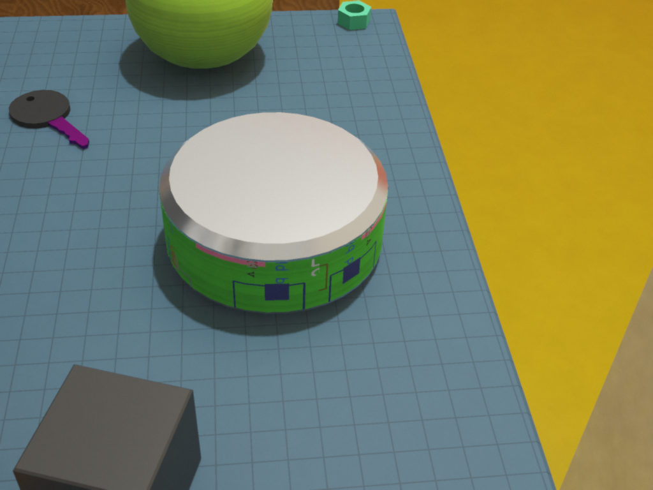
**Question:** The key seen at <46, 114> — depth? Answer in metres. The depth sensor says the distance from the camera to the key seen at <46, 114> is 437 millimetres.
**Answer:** 0.437

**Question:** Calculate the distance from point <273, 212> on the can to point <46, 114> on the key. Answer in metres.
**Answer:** 0.168

